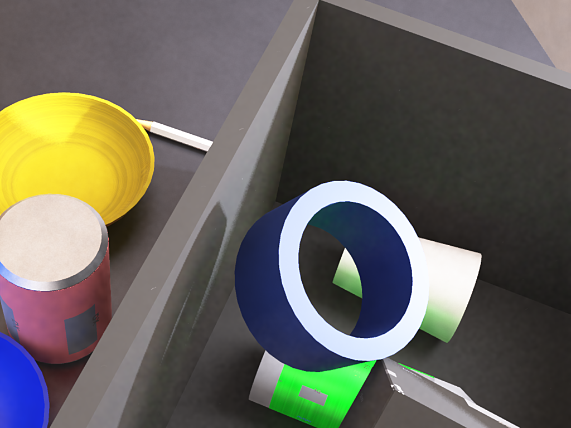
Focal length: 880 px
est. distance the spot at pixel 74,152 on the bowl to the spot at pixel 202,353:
21 centimeters
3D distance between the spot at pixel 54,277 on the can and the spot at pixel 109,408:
16 centimeters
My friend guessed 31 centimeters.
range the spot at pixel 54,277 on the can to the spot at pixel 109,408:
16 centimeters
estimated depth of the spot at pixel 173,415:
61 centimeters
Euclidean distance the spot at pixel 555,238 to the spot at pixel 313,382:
21 centimeters
